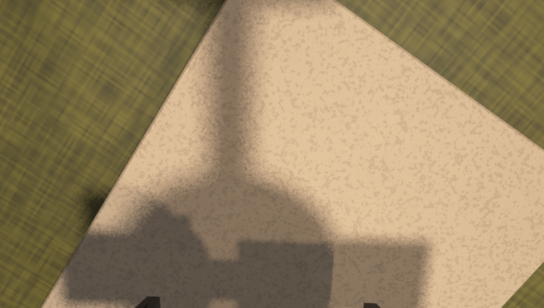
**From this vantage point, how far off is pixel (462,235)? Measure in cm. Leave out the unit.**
17

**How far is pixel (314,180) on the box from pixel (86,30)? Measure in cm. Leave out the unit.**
11.2

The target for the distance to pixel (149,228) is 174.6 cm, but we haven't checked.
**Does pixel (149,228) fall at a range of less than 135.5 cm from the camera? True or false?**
true

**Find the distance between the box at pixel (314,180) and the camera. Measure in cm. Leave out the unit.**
16.4

